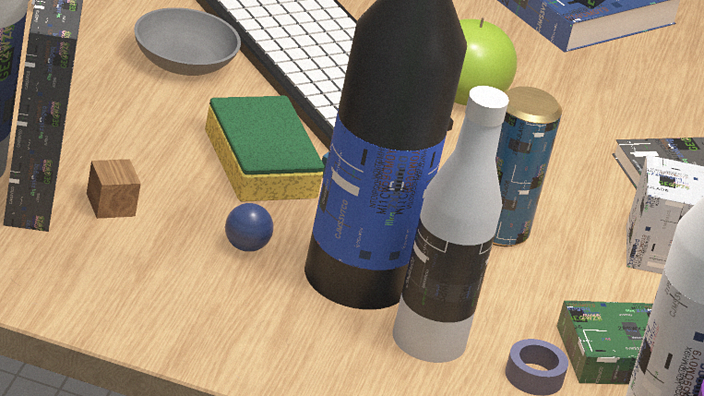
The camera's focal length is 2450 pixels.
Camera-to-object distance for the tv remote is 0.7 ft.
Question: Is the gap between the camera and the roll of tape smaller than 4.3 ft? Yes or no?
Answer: No

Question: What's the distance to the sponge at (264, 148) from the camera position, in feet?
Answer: 6.8

